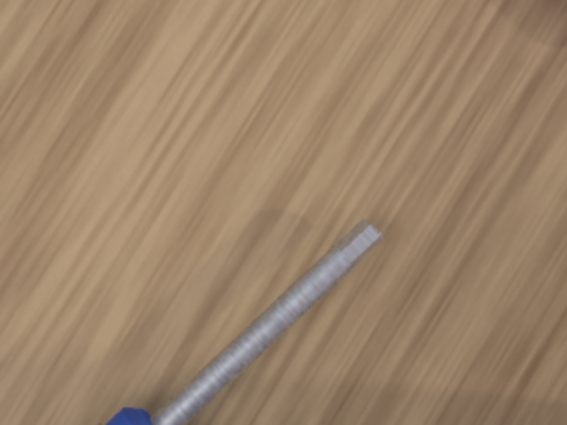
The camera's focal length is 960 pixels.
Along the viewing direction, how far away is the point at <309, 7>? Around 249 millimeters.
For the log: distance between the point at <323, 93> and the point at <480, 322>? Roughly 72 millimeters in a straight line.
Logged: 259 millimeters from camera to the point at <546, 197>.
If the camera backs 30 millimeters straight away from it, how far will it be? That would be 289 millimeters.
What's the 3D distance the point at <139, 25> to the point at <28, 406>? 100 millimeters
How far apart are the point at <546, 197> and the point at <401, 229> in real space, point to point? I get 40 millimeters.
